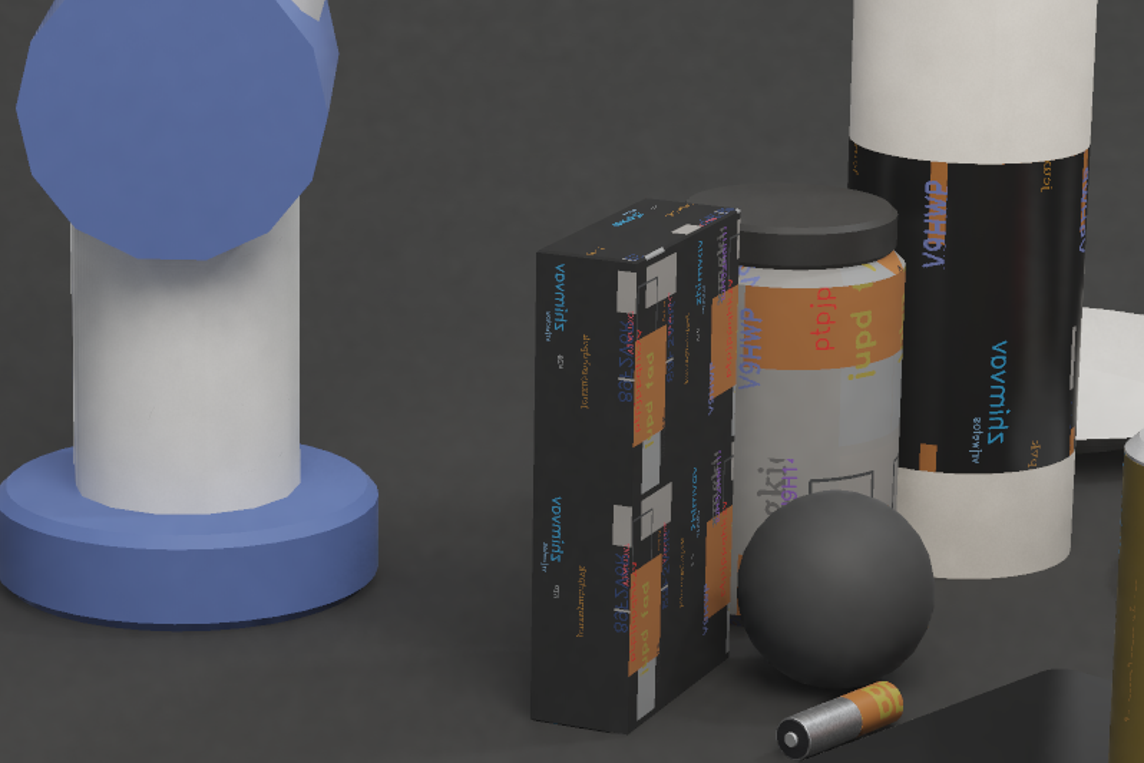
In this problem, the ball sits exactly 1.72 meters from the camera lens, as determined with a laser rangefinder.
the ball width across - 0.08 meters
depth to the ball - 1.72 meters
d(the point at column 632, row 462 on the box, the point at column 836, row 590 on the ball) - 0.11 meters
